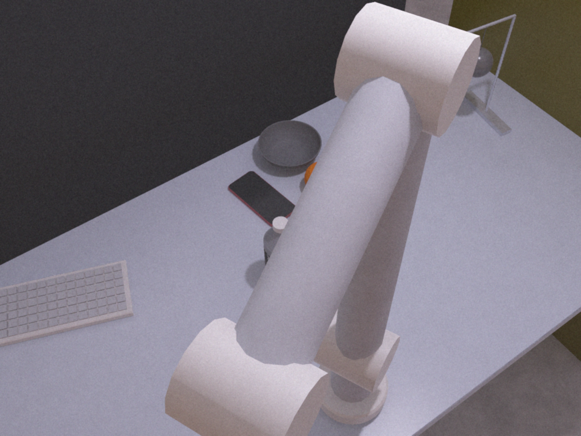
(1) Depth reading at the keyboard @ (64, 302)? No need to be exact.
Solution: 51 in
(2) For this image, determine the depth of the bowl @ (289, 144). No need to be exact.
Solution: 61 in
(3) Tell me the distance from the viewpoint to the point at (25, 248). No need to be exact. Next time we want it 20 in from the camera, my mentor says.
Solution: 65 in
